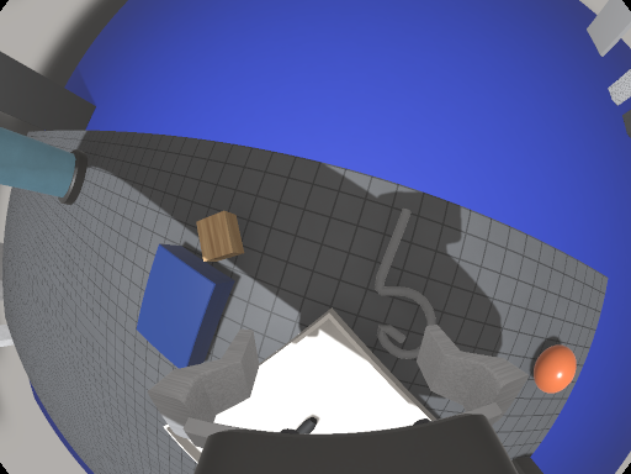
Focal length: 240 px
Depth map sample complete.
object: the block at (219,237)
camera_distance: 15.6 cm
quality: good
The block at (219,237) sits 15.6 cm from the camera.
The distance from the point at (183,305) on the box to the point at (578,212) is 135.2 cm.
